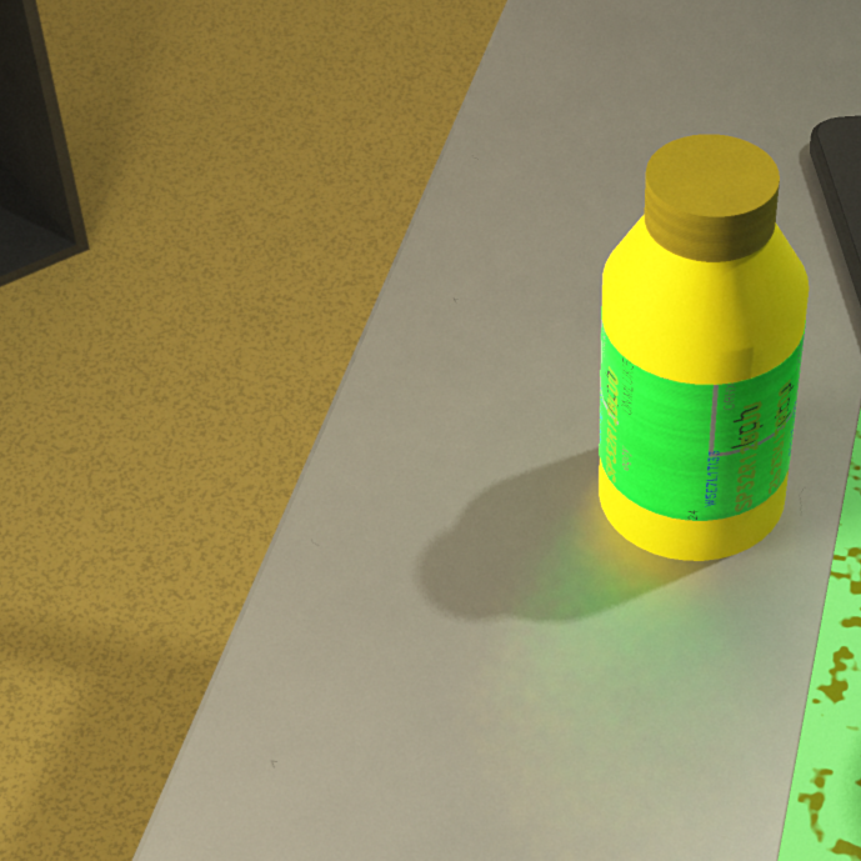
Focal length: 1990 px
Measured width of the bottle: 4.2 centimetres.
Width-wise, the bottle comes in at 4.2 centimetres.
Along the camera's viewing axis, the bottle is 40.3 centimetres out.
